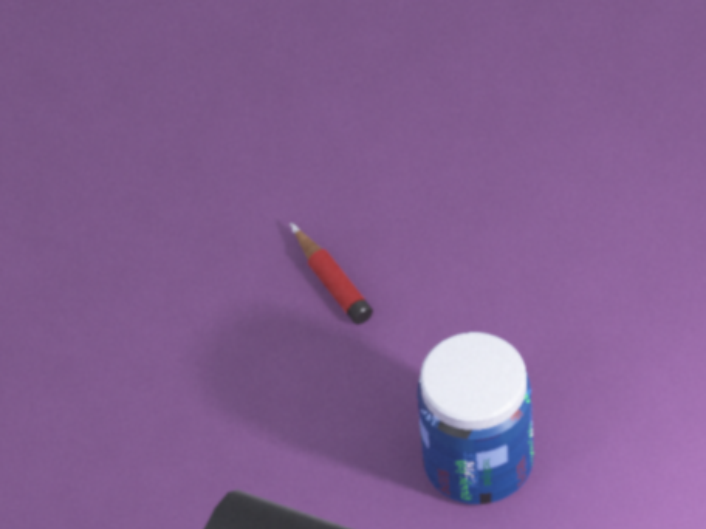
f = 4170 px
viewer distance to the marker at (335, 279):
10 ft
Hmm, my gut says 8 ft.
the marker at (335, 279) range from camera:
10 ft
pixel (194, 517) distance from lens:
9 ft
